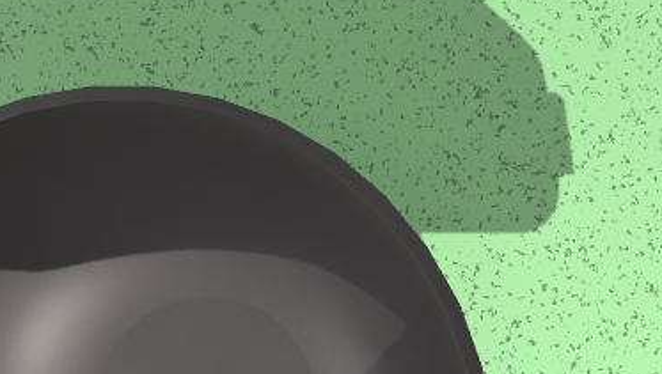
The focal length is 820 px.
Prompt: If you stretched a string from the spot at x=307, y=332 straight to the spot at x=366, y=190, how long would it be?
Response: 7 centimetres.

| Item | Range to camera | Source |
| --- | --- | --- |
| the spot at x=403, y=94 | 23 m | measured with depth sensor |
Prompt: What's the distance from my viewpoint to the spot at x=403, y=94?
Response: I think there's been a mix-up: it looks like 22.9 centimetres, not 23 m.

